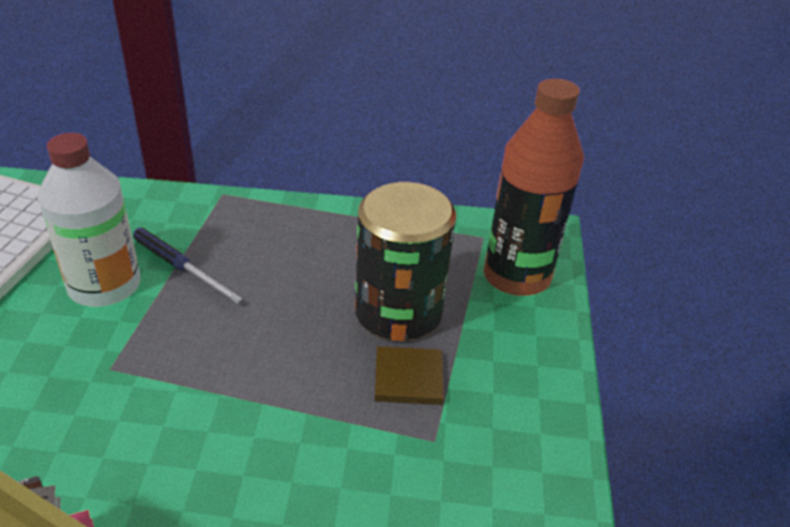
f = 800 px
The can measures 7.1 cm across.
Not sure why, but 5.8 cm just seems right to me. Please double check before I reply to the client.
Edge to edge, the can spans 7.1 cm.
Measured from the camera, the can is 59.3 cm away.
